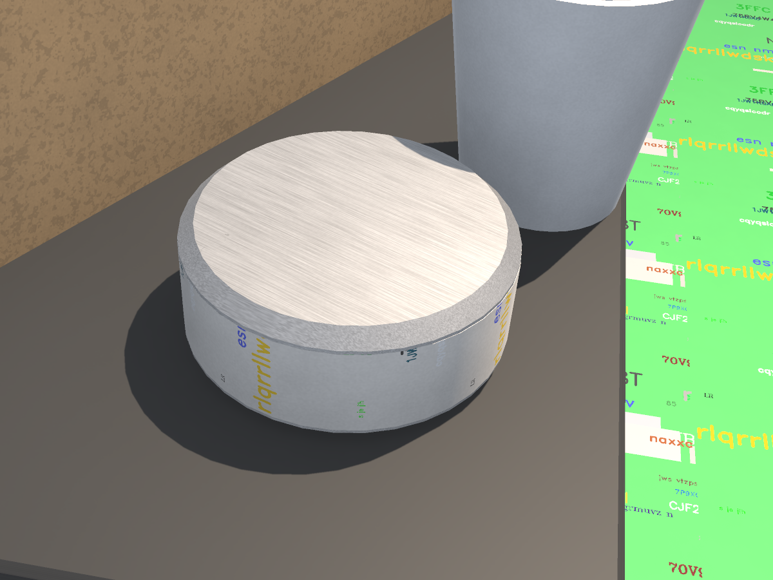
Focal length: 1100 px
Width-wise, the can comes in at 8 centimeters.
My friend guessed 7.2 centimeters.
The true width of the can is 8 centimeters.
